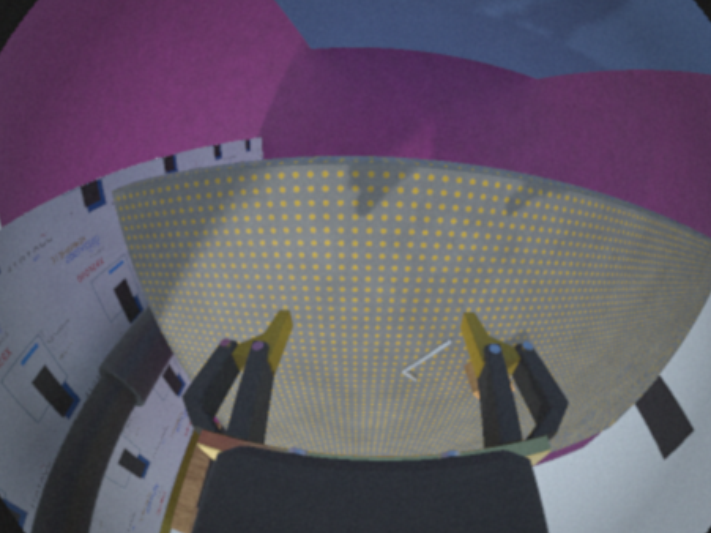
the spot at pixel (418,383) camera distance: 8.6 inches
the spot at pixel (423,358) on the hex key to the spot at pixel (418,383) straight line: 1.5 inches
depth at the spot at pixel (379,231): 5.9 inches
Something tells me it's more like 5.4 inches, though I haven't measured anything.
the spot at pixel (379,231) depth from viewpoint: 5.9 inches
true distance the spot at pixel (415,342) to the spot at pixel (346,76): 37.5 inches
